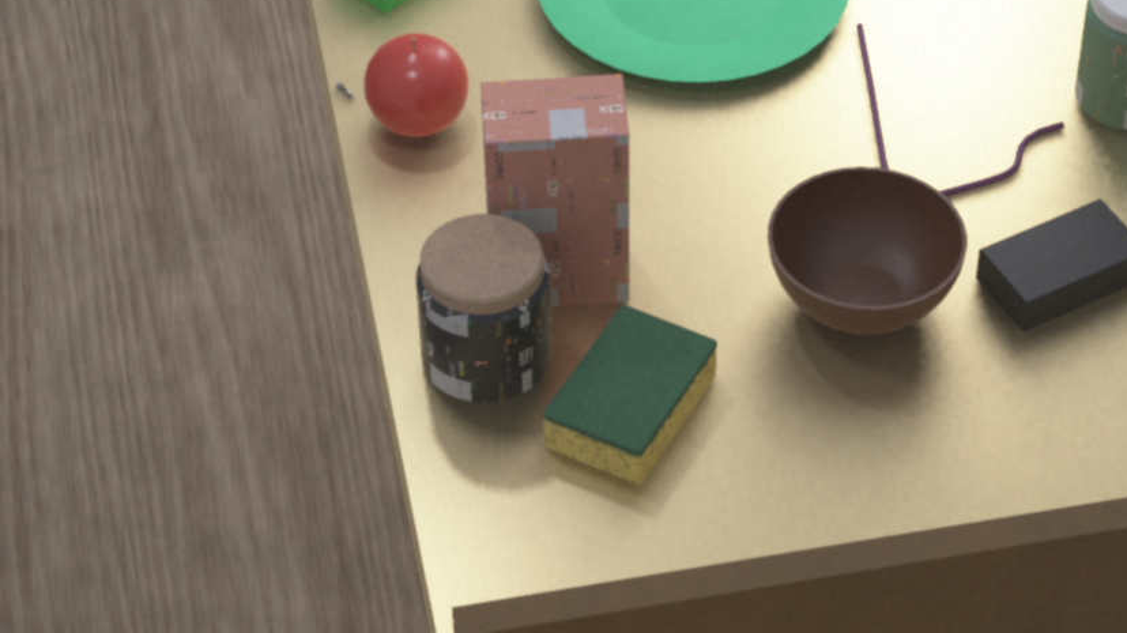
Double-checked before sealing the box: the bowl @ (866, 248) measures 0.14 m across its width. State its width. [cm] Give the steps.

Physical size = 14.0 cm (given)
No estimate is needed, so the answer is 14.0 cm.
